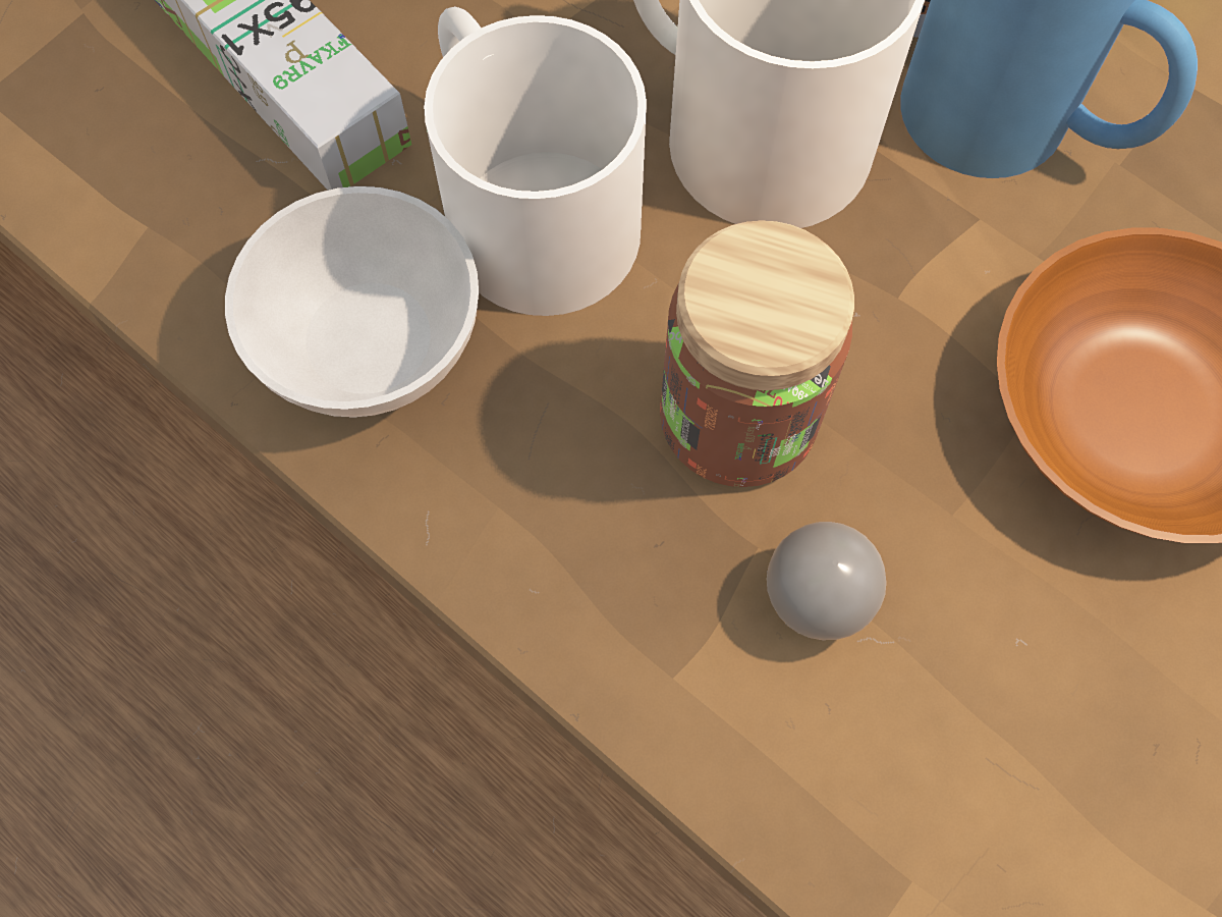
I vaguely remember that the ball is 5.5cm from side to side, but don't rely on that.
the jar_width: 6cm
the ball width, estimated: 4.1cm
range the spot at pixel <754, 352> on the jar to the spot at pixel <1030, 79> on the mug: 18.1cm
